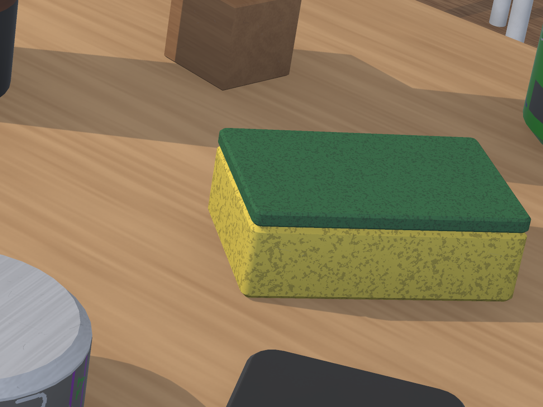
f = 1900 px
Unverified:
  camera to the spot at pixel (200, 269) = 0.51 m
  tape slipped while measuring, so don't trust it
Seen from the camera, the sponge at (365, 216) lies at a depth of 0.66 m.
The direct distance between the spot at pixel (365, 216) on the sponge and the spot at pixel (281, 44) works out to 0.19 m.
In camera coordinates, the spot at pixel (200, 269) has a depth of 0.68 m.
